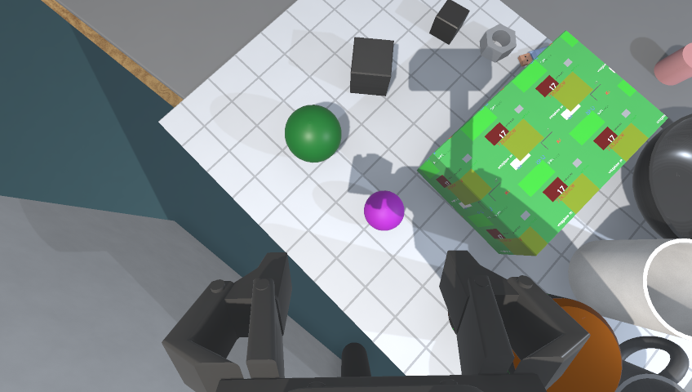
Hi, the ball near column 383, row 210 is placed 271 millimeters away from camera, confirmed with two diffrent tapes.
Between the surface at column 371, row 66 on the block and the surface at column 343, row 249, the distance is 187 millimeters.
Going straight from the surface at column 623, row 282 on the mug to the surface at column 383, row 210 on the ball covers 203 millimeters.
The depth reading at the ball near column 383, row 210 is 271 millimeters.
